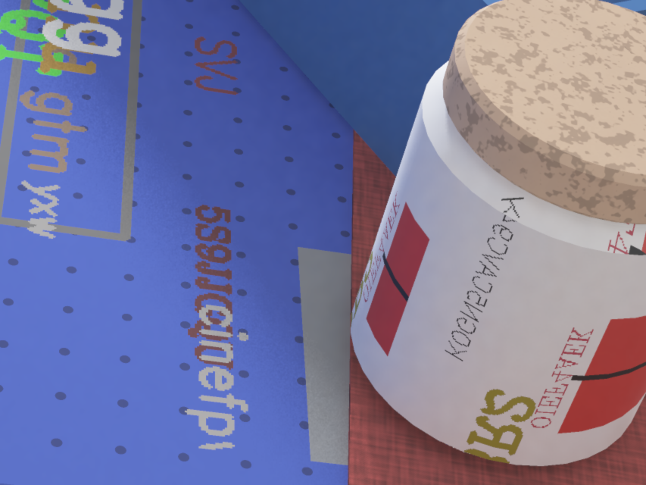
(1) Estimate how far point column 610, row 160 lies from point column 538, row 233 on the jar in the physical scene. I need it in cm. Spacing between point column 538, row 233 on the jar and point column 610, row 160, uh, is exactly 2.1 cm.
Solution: 2.1 cm
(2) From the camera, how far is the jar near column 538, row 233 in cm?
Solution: 35.3 cm
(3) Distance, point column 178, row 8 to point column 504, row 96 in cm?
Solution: 18.2 cm
